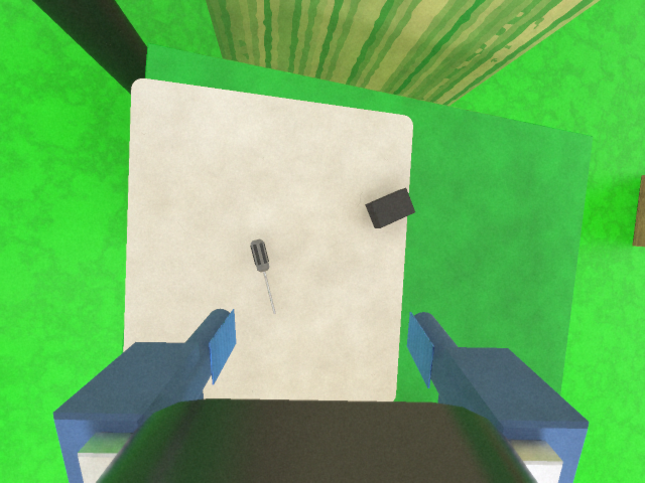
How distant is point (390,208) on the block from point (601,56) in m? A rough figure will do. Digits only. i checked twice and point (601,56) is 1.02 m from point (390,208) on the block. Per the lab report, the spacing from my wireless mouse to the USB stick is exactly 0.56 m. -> 1.02
